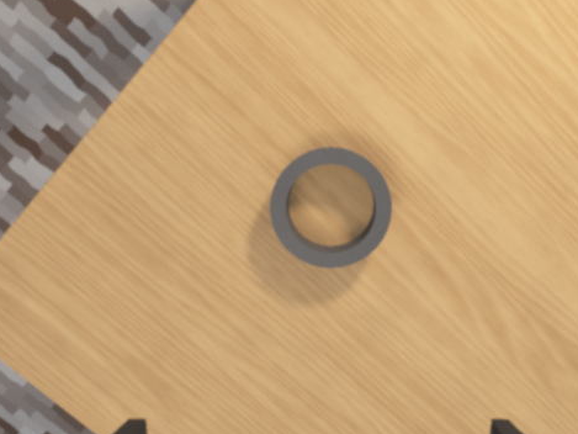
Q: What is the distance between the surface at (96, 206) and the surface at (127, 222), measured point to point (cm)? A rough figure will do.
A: 3 centimetres
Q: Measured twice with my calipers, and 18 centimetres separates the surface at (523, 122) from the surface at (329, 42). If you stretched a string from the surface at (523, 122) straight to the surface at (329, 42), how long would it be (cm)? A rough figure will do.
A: 18 centimetres
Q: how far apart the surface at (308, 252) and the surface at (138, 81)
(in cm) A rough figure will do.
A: 21 centimetres
